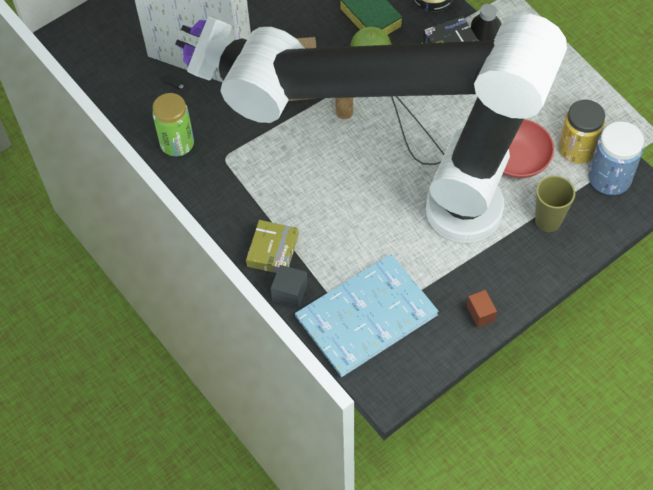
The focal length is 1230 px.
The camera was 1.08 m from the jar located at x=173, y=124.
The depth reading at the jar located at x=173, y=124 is 1.08 m.
